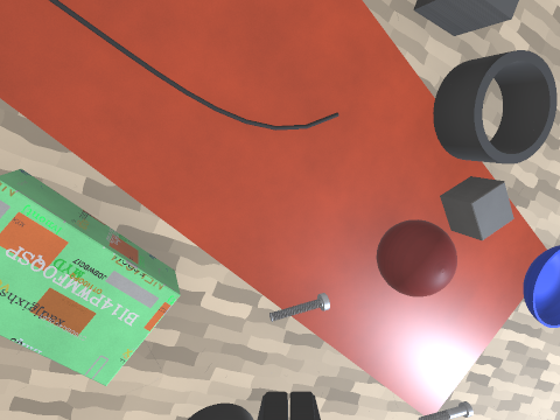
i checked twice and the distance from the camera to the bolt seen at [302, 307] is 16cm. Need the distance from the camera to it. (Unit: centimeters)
16cm

